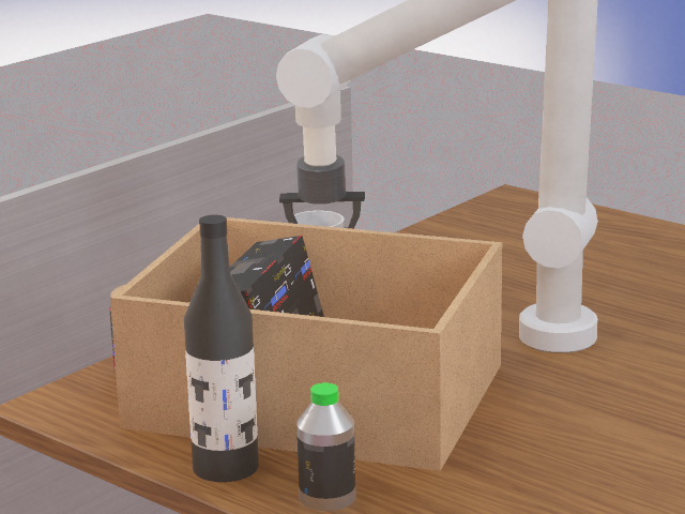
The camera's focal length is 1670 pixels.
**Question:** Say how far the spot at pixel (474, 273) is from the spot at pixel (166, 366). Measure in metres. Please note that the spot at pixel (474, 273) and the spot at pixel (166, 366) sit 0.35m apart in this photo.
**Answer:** 0.35 meters

